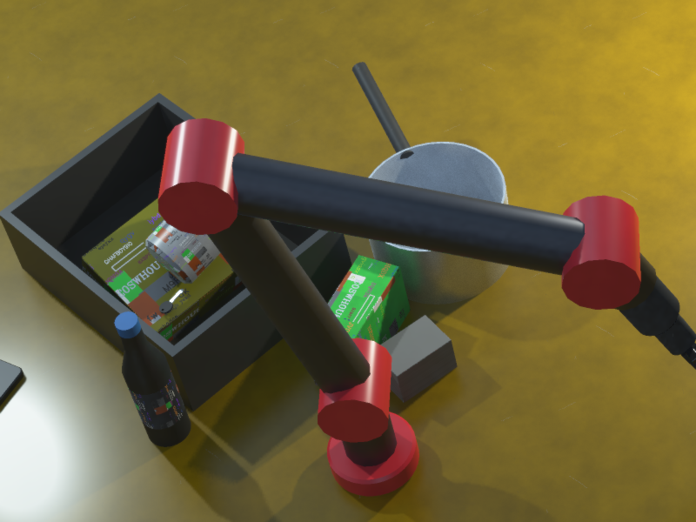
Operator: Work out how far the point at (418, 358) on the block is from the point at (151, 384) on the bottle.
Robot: 0.35 m.
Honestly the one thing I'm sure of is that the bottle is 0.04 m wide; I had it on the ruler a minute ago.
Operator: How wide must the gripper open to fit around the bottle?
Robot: 0.04 m.
